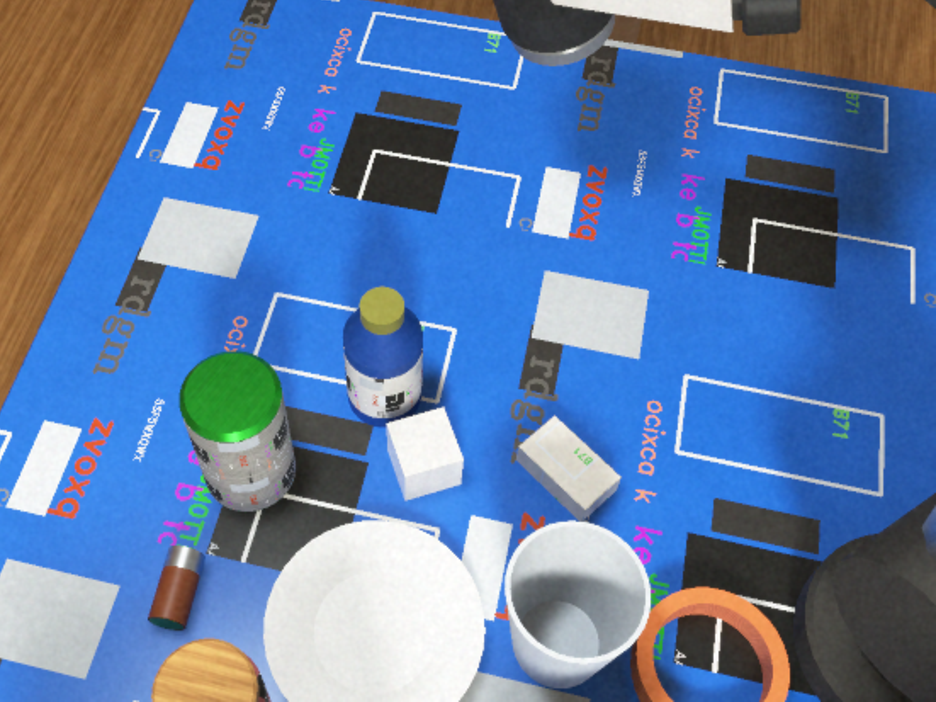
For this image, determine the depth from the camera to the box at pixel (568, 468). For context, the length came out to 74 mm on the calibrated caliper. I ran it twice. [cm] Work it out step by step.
True span = 7.4 cm (given)
Edges: (532, 436), (602, 501)
Span in the image = sqrt((602 - 532)^2 + (501 - 436)^2) = 96 px
Focal length: about 1160 px
Distance = focal length * true span / span in the image = 1160 * 7.4 / 96 = 89.4 cm
